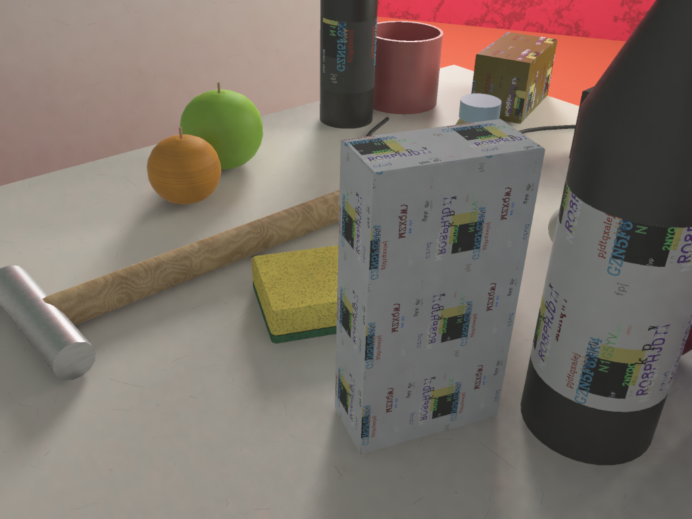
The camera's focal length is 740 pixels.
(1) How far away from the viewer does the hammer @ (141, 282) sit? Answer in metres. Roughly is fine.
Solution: roughly 0.51 metres
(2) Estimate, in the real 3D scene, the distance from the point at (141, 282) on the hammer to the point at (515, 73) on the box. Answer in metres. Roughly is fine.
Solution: roughly 0.5 metres
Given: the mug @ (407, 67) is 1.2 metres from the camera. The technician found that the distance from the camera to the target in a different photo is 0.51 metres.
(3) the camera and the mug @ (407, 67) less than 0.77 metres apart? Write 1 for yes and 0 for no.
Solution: 0
